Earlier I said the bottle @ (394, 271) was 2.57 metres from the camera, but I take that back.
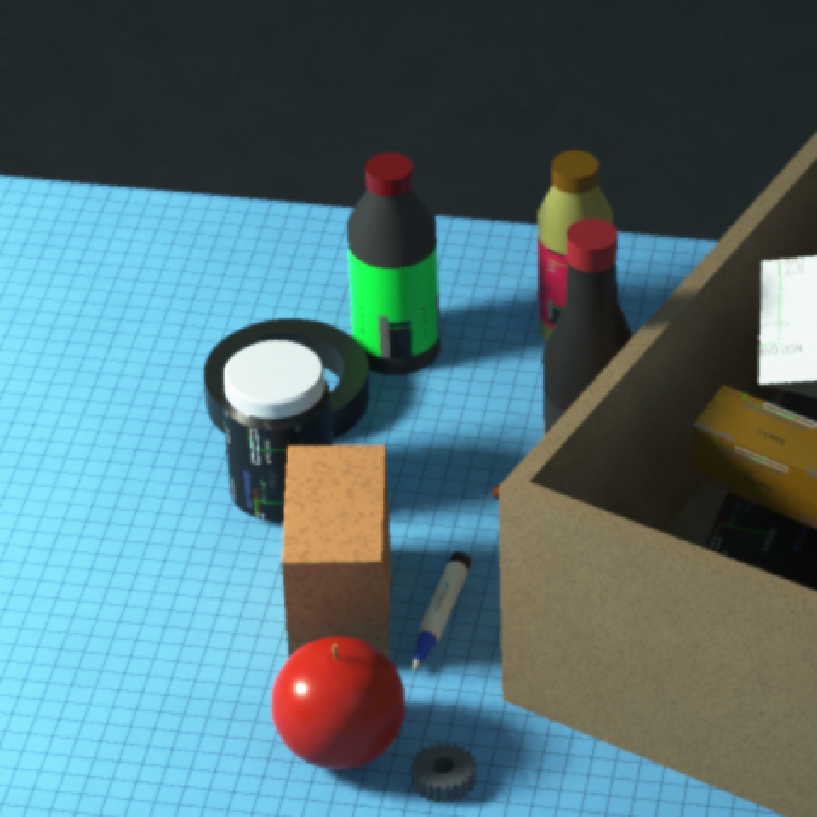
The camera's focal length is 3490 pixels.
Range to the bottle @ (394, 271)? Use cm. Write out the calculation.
True size ≈ 5.6 cm
Endpoints: (350, 266), (437, 262)
Apparent size = √((437 - 350)² + (266 - 262)²) = 87 px
Depth = focal length × true size / apparent size = 3490 × 5.6 / 87 = 224.6 cm
